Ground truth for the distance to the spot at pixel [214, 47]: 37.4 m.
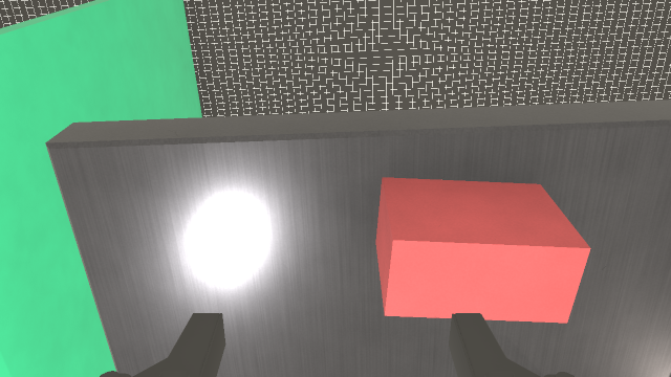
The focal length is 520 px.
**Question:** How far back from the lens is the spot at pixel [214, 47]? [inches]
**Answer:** It looks closer to 37.4 inches, so I'd double-check that 37.4 m.

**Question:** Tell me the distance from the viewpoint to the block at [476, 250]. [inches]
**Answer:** 7.1 inches.

